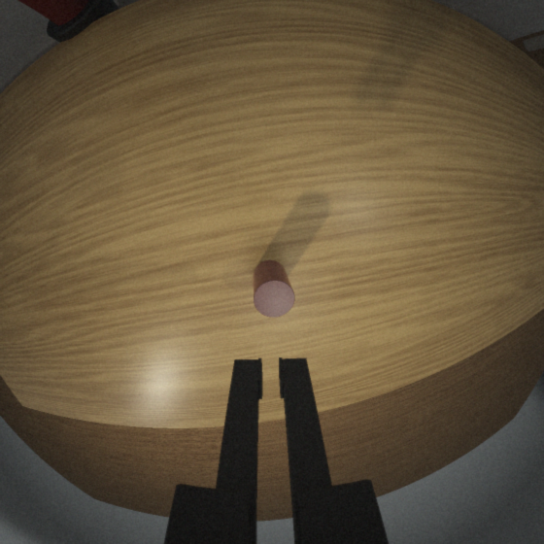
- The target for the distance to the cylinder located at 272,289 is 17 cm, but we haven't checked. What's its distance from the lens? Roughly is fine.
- about 18 cm
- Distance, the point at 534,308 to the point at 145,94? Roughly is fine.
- about 80 cm
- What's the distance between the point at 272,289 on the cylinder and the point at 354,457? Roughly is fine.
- about 237 cm
